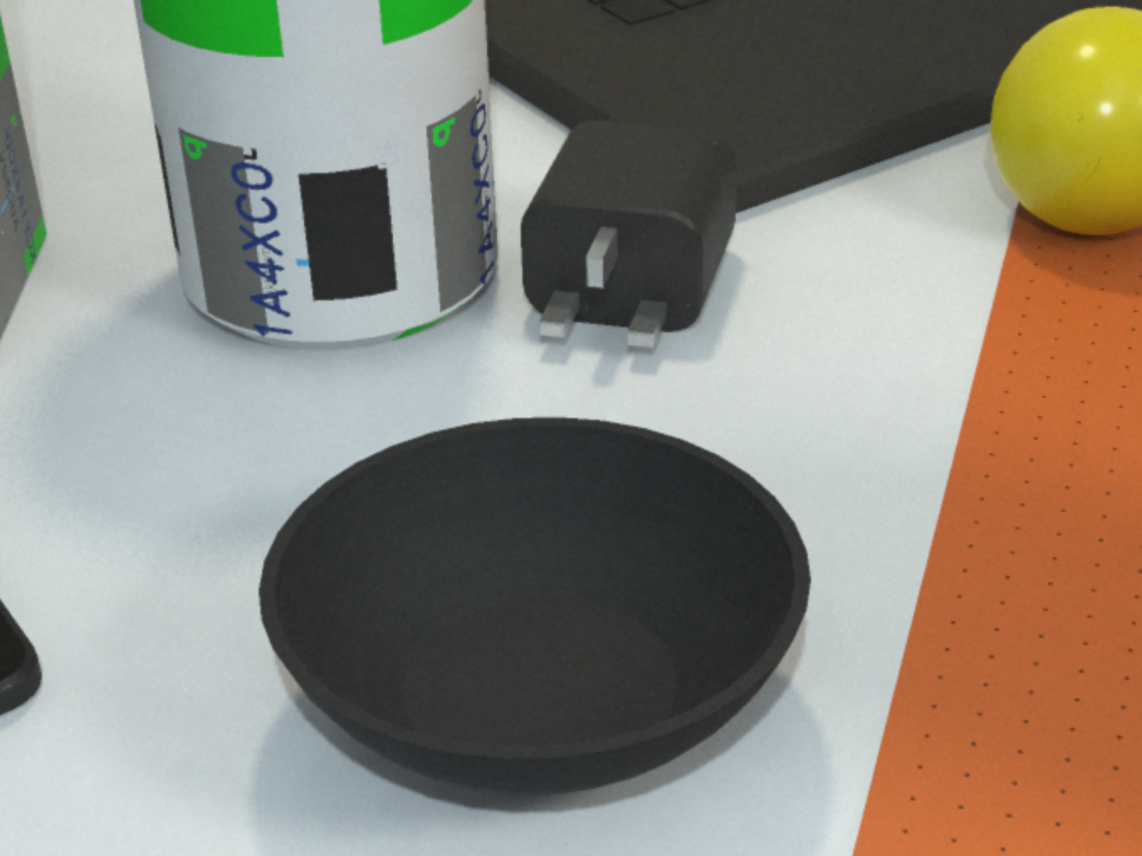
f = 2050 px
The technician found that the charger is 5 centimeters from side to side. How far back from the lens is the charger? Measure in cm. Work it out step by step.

True span = 5.0 cm (as stated)
Endpoints: (520, 224), (726, 243)
Apparent span = √((726 - 520)² + (243 - 224)²) = 207 px
Depth = focal length · true span / apparent span = 2050 · 5.0 / 207 = 49.5 cm
